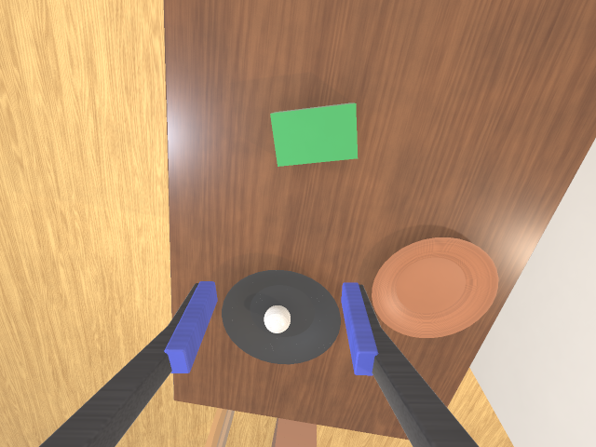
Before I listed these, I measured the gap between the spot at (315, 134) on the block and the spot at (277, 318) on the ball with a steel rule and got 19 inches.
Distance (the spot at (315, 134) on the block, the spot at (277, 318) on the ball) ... 19 inches
